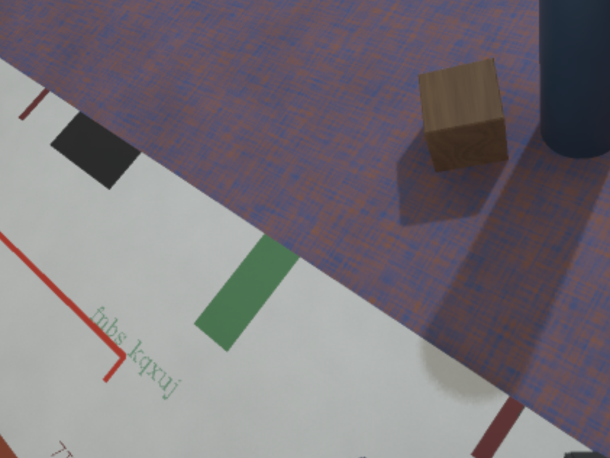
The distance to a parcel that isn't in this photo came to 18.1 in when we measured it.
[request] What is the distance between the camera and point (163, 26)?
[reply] 12.4 in.
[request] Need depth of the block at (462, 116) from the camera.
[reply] 7.8 in.
